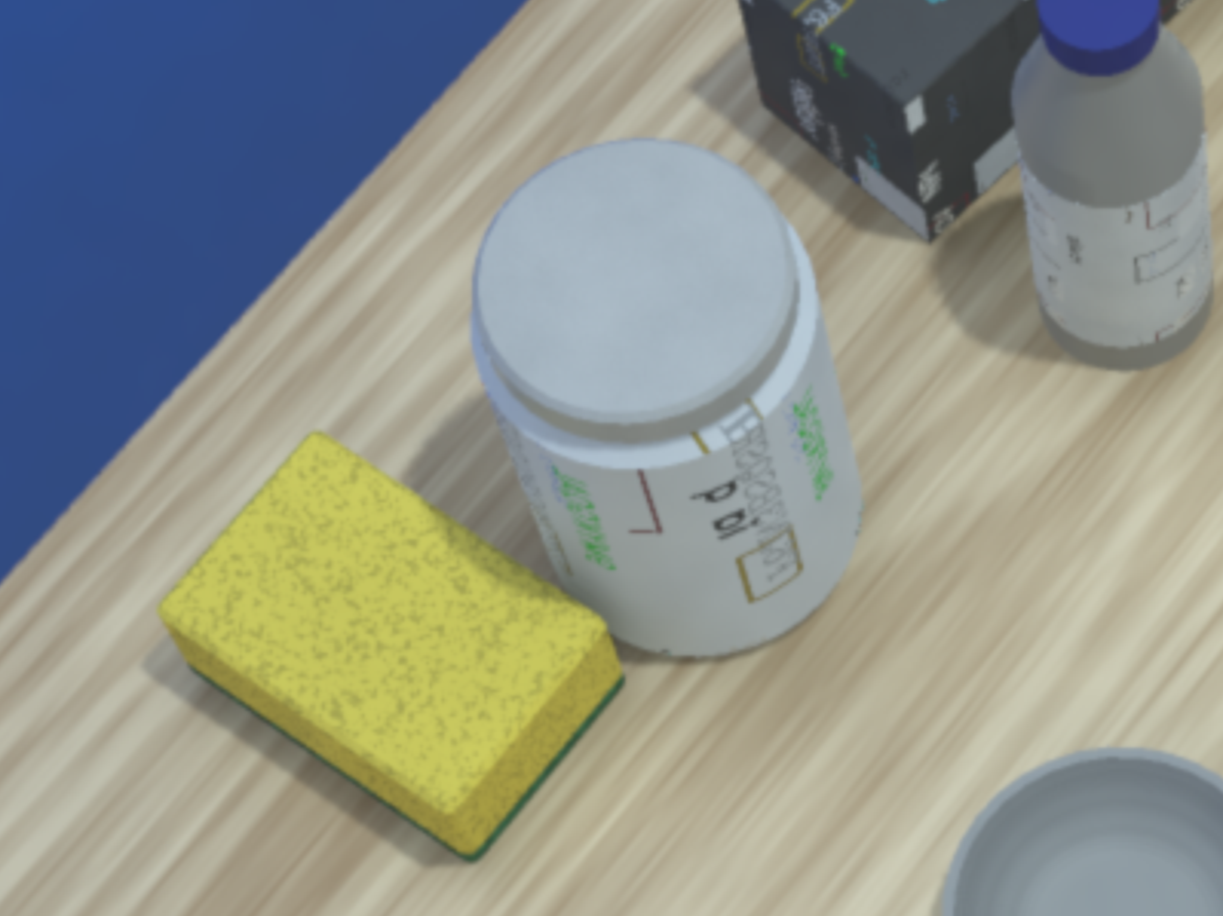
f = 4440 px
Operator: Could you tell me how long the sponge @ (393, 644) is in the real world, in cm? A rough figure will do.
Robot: 11 cm.
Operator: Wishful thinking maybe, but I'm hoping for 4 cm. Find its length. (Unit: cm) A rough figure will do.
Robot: 11 cm.
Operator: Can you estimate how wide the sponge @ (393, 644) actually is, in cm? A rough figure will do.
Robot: 7 cm.
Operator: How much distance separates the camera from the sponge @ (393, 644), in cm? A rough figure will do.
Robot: 115 cm.
